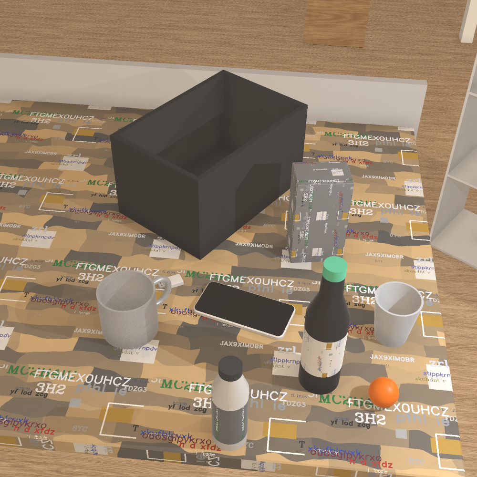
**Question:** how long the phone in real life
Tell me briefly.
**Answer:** around 0.152 metres

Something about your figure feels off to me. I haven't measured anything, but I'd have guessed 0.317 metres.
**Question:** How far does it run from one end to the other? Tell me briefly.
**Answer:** About 0.152 metres.

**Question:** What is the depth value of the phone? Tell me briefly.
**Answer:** 1.14 metres, roughly.

